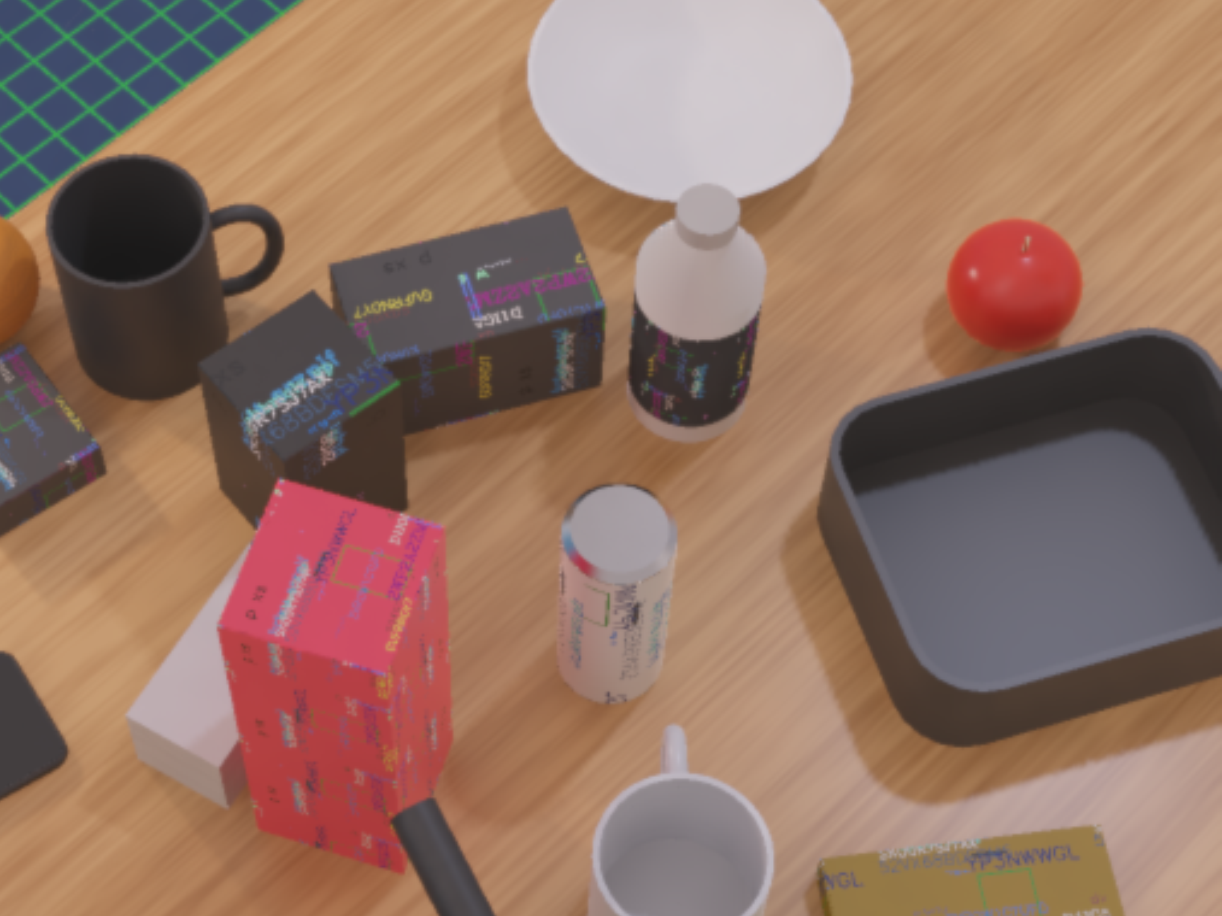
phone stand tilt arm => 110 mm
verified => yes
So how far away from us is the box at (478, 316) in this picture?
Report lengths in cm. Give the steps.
Actual size ≈ 12.0 cm
Edge pixels: (370, 348), (600, 291)
Apparent size = √((600 - 370)² + (348 - 291)²) = 237 px
Focal length ≈ 2630 px
Distance = focal length × actual size / apparent size = 2630 × 12.0 / 237 = 133.2 cm
